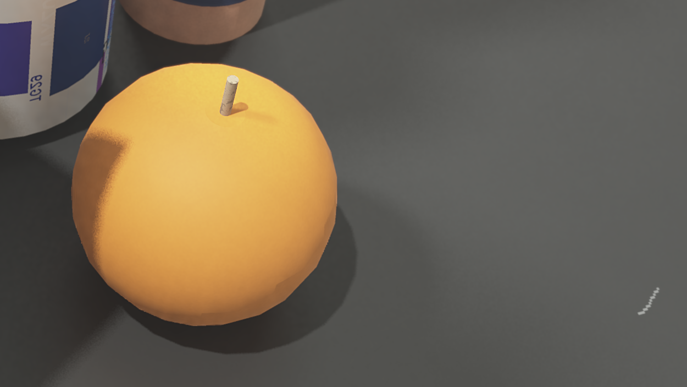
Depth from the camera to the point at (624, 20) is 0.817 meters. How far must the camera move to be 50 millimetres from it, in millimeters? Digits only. 767
